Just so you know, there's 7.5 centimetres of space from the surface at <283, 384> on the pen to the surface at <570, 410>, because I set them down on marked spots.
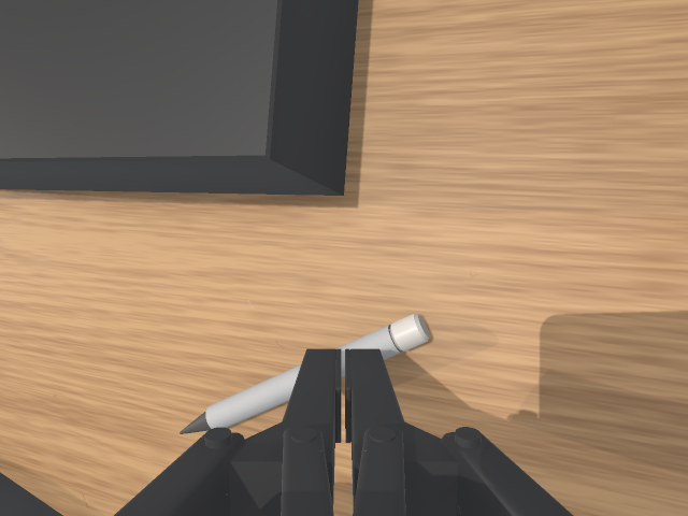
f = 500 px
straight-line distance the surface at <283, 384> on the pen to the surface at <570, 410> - 7.5 centimetres.
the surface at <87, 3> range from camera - 12.2 centimetres.
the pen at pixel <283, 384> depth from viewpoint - 14.1 centimetres.
